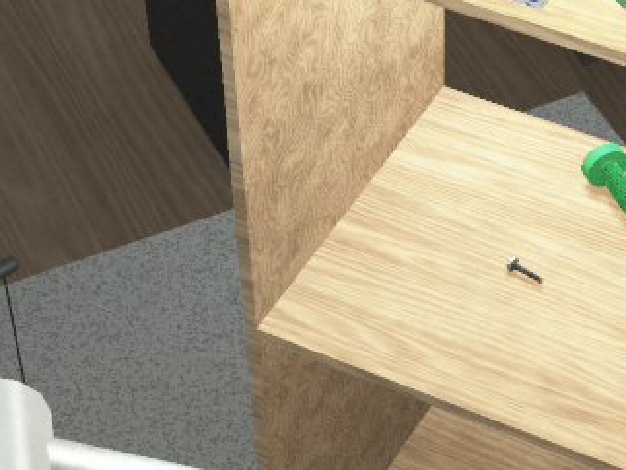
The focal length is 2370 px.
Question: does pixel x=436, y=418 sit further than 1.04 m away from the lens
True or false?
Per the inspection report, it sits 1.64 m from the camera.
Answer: True.

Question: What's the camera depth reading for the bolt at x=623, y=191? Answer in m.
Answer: 1.37 m from the camera.

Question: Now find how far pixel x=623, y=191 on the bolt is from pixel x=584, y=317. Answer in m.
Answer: 0.09 m

